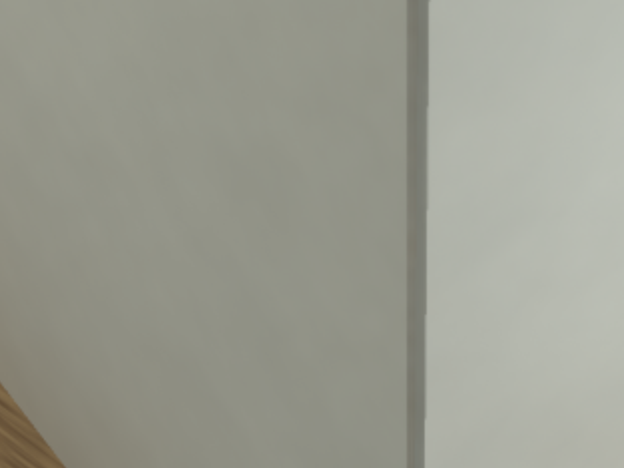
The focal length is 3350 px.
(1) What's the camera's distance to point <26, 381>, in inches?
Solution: 58.3 inches
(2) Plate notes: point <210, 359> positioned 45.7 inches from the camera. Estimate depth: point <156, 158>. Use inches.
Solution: 43.5 inches
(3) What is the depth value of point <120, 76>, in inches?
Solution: 43.2 inches
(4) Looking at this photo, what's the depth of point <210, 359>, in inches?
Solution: 45.7 inches
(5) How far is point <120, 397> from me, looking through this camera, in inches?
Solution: 50.5 inches
